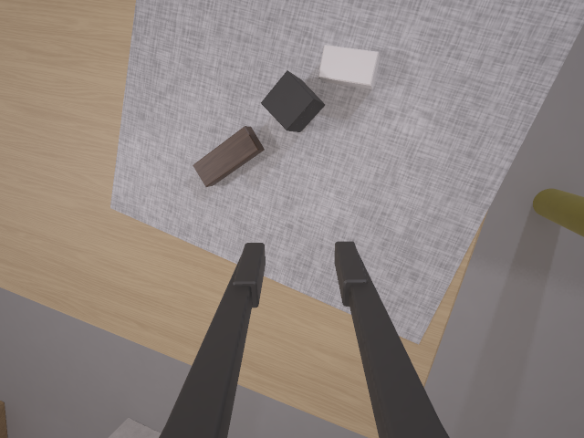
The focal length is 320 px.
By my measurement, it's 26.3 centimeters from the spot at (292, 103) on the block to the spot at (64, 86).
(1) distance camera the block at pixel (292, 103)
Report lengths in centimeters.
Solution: 23 centimeters.
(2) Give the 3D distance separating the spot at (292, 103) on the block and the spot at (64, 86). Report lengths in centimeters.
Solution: 26.3 centimeters.
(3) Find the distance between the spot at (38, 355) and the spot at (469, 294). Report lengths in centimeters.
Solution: 188.1 centimeters.
